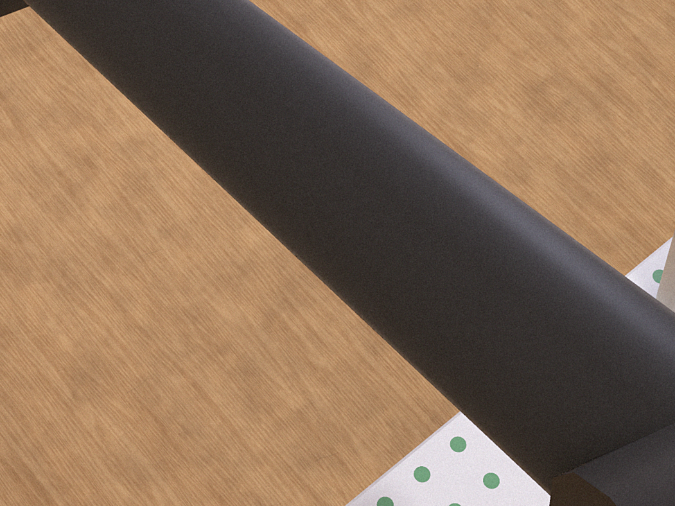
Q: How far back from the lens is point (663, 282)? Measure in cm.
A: Roughly 84.4 cm.
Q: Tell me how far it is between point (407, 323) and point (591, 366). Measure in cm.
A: Roughly 6 cm.
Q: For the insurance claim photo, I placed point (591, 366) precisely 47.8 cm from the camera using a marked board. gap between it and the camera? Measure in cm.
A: 47.8 cm.
